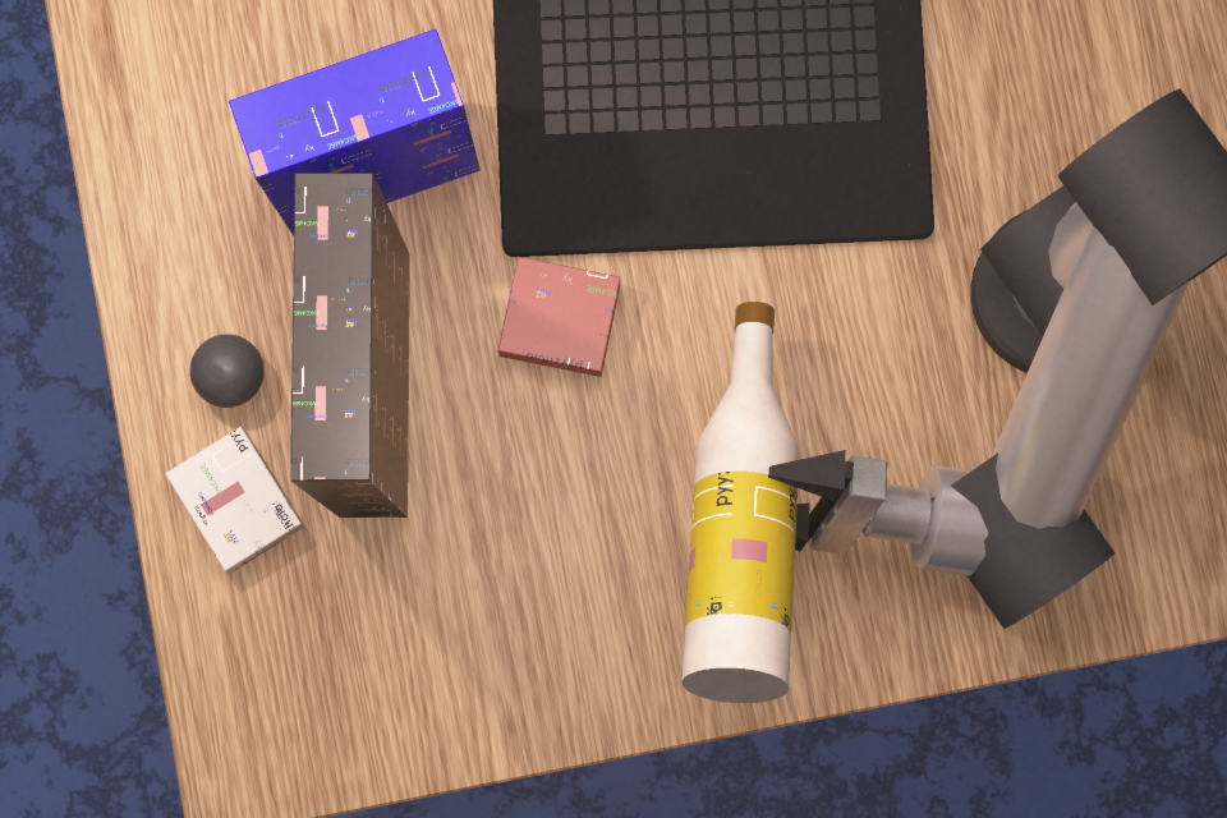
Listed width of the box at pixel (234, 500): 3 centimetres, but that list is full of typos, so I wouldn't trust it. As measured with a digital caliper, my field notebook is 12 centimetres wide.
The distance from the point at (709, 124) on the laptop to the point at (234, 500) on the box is 47 centimetres.
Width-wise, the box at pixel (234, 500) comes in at 7 centimetres.
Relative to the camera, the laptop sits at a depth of 193 centimetres.
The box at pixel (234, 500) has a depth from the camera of 188 centimetres.
